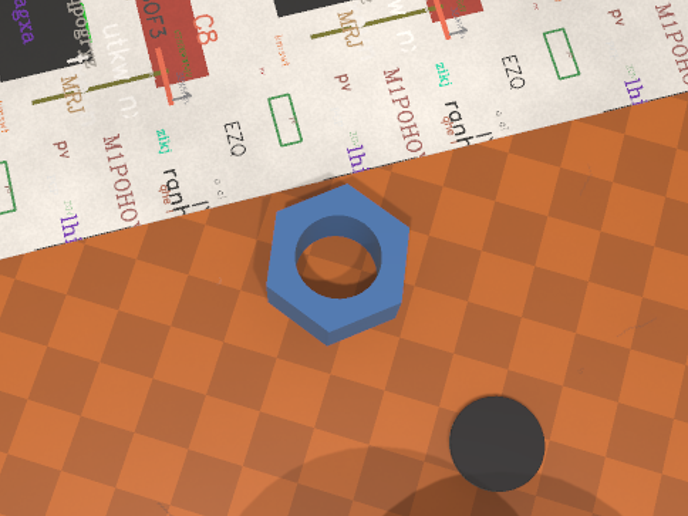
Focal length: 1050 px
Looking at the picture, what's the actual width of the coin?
around 2.3cm
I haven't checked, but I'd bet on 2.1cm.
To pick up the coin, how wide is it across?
around 2.3cm
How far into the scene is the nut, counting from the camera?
around 25.7cm
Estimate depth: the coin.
around 25.4cm
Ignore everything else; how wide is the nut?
around 3.2cm
